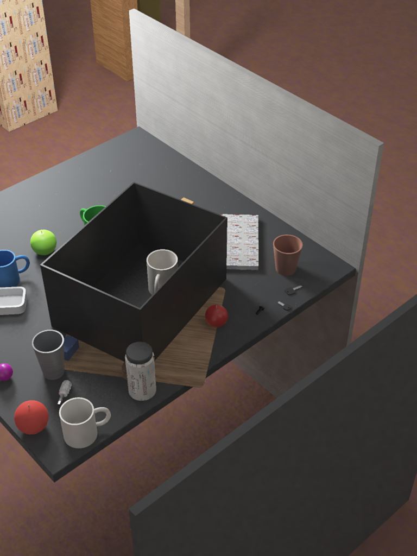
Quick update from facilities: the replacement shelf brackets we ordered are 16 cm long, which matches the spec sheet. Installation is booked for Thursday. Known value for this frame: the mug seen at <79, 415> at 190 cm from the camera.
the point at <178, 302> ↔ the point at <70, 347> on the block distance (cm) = 28
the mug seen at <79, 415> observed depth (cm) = 190
